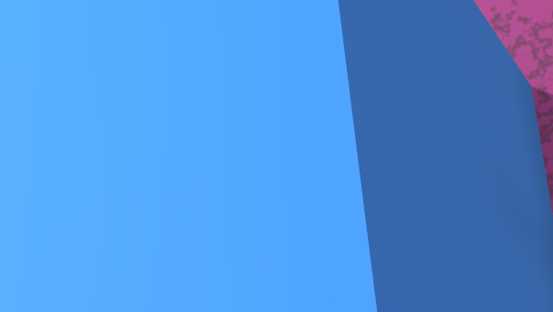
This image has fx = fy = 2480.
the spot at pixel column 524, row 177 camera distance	111.5 centimetres
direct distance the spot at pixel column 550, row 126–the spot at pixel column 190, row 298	35 centimetres
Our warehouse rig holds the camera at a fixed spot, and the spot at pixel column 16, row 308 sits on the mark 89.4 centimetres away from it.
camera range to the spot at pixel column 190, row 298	86.7 centimetres
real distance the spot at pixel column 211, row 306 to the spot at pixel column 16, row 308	7.7 centimetres
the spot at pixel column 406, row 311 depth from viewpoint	87 centimetres
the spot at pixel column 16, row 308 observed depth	89.4 centimetres
